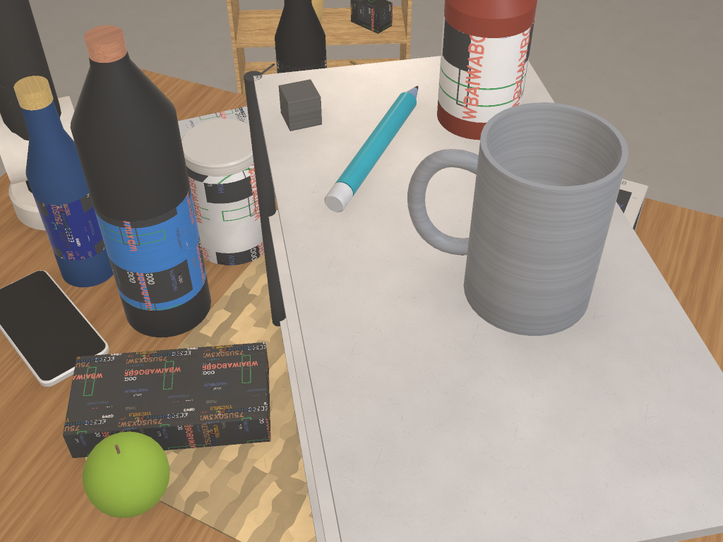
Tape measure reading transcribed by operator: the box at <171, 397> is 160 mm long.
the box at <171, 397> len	160 mm.
